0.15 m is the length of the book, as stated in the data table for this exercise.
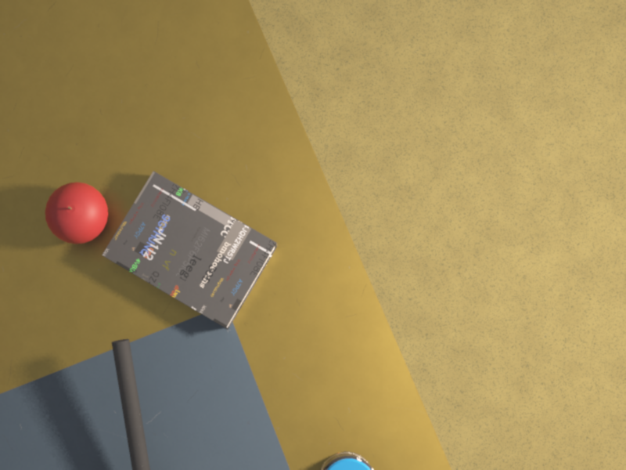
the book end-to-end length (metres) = 0.15
